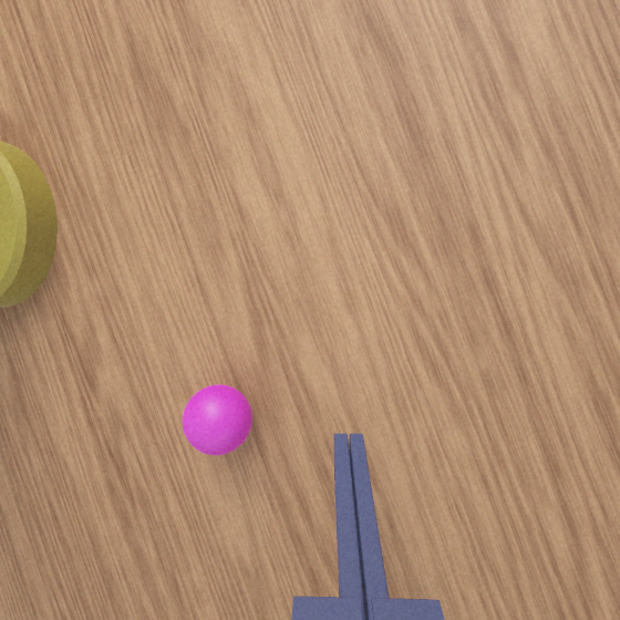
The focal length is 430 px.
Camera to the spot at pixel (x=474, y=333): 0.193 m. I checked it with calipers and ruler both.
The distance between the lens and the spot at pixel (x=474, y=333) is 0.193 m.
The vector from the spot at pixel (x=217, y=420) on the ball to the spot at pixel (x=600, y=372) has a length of 0.168 m.
